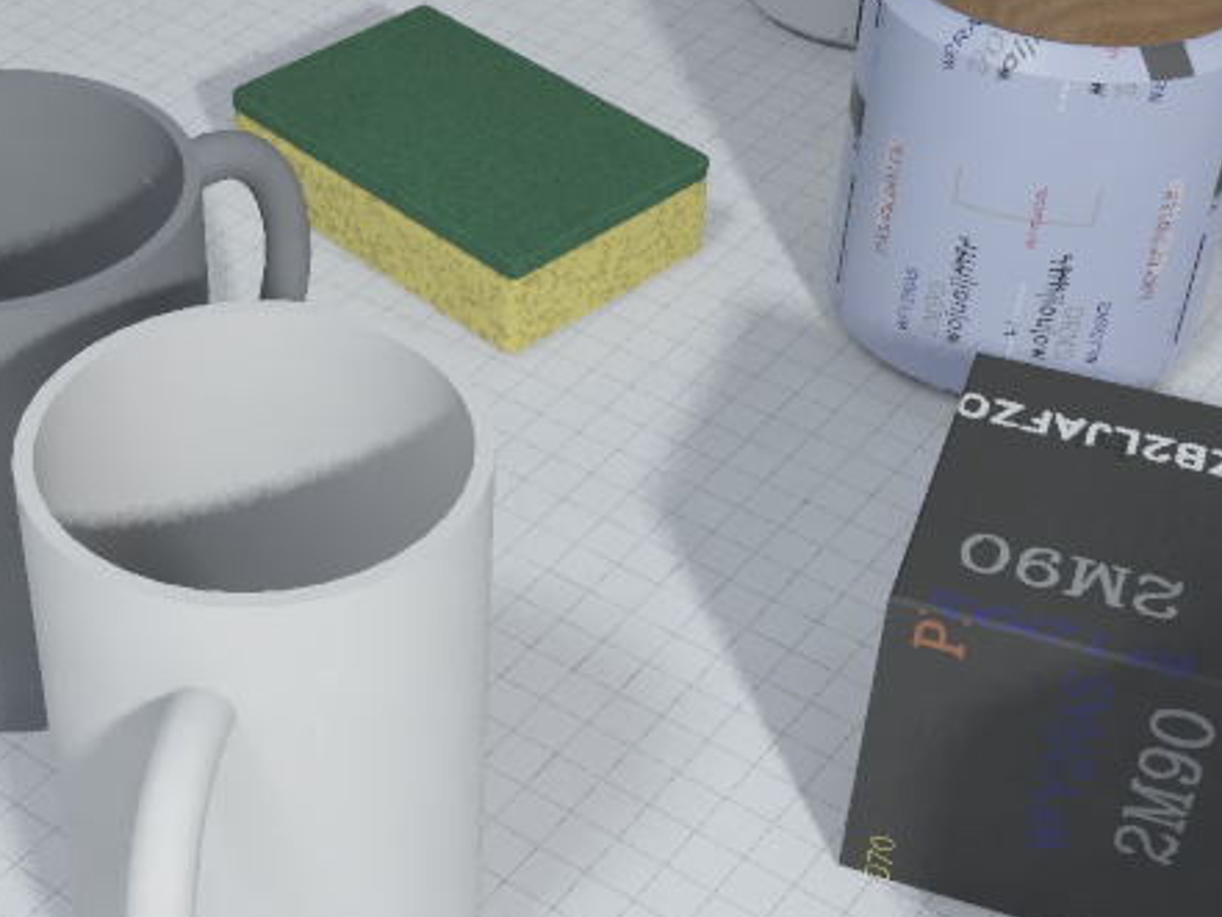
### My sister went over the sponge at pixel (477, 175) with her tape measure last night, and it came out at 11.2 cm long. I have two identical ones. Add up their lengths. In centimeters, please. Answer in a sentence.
Going by the figure you gave, it's 22.4 cm.

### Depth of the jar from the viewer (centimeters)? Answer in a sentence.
Seen from the camera, the jar lies at a depth of 47.5 cm.

